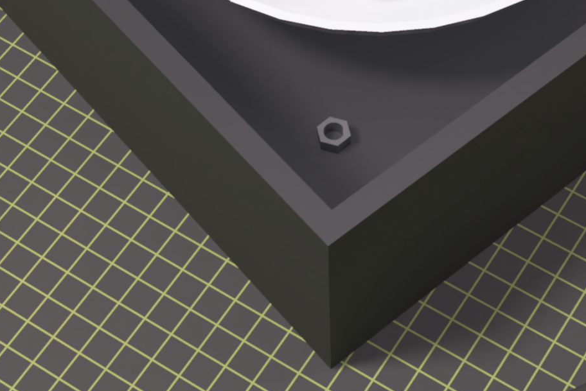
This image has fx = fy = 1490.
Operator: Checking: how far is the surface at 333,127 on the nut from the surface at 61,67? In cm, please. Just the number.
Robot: 9.1
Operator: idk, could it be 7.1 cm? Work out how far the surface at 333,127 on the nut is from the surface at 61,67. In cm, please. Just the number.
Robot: 9.1
